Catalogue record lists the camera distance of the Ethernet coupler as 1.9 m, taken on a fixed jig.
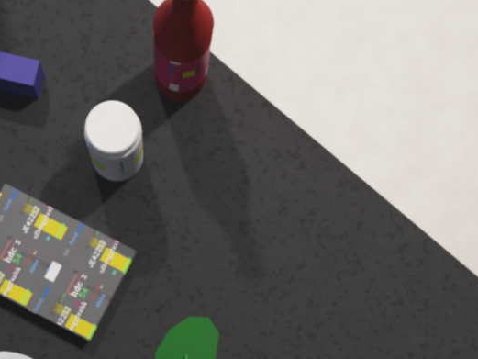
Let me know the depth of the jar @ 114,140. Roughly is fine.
1.08 m
